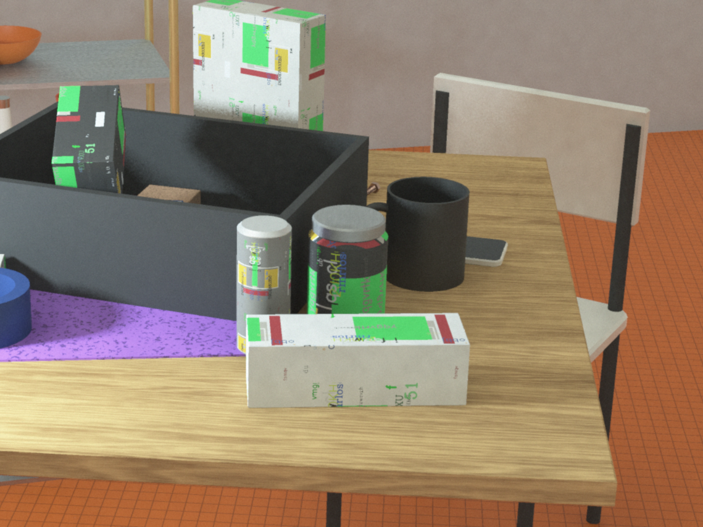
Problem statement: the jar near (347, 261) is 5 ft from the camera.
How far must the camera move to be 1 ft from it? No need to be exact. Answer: 4 ft
